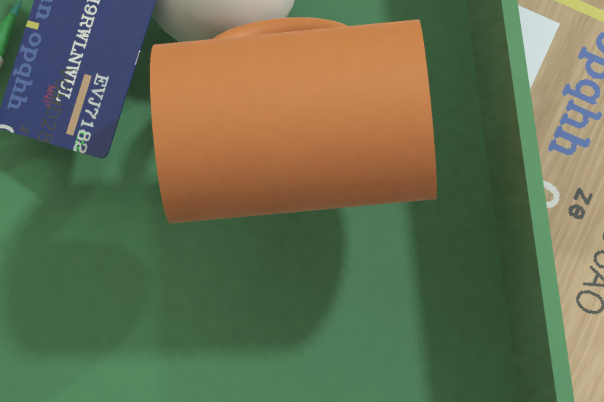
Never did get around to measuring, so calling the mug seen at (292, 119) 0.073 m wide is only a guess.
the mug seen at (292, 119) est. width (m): 0.1
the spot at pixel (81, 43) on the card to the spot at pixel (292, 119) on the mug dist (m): 0.128
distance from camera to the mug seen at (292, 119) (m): 0.648
